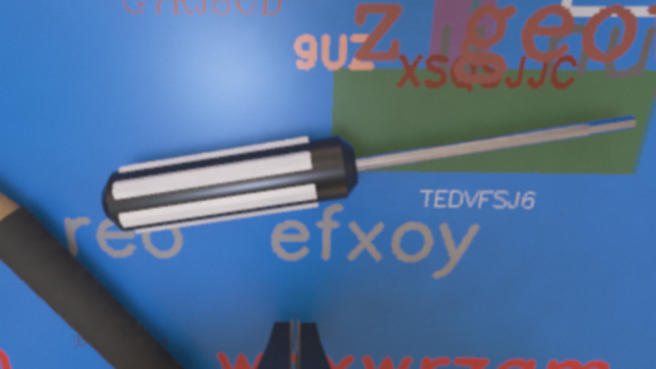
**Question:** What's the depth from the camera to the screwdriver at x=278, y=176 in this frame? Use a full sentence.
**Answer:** The screwdriver at x=278, y=176 is at a depth of 9.6 cm.

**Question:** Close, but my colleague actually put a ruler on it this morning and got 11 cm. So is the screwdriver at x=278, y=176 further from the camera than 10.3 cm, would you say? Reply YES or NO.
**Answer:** YES

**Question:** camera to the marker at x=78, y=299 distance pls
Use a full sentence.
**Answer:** The marker at x=78, y=299 has a depth from the camera of 12.3 cm.

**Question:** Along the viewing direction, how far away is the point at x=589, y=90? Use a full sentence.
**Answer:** The point at x=589, y=90 is at a depth of 12.6 cm.

